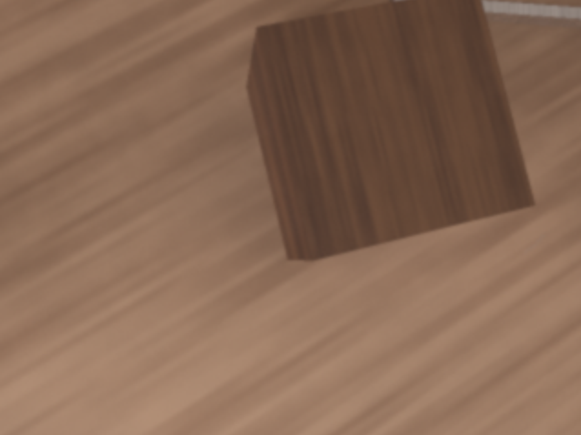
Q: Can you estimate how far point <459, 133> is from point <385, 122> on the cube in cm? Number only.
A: 1.2
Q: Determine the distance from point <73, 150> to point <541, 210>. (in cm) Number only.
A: 10
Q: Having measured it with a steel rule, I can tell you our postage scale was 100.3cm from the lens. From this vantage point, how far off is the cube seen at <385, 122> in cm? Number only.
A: 10.4
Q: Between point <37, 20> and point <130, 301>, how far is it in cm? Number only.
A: 5.9
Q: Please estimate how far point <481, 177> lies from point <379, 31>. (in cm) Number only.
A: 2.8
